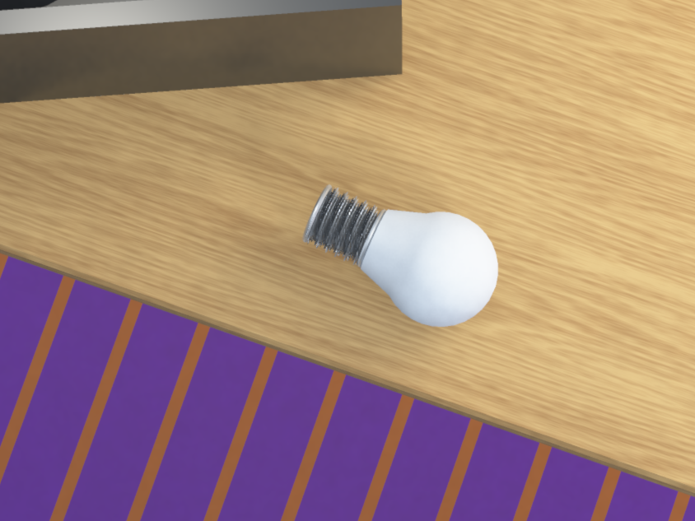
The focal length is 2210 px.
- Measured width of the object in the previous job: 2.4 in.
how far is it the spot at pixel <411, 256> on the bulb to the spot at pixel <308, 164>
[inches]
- The straight-line distance between the spot at pixel <411, 256> on the bulb and the spot at pixel <308, 164> is 2.9 in.
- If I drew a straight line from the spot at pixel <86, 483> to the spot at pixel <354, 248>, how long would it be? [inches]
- The distance from the spot at pixel <86, 483> to the spot at pixel <354, 248> is 34.2 in.
